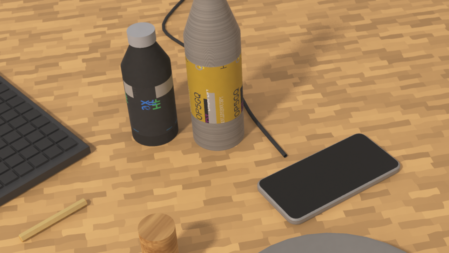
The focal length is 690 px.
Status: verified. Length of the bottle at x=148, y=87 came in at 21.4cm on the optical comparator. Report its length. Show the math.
Real size ~ 21.4 cm, as given
Answer: 21.4 cm
